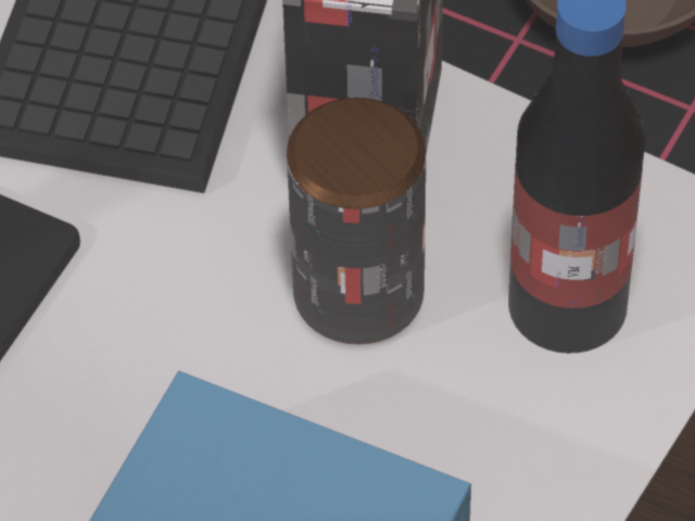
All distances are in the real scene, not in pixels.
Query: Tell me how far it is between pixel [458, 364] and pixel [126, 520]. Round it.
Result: 0.2 m
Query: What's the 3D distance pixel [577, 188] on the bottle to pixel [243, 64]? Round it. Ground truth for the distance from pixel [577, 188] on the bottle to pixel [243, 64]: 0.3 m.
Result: 0.3 m
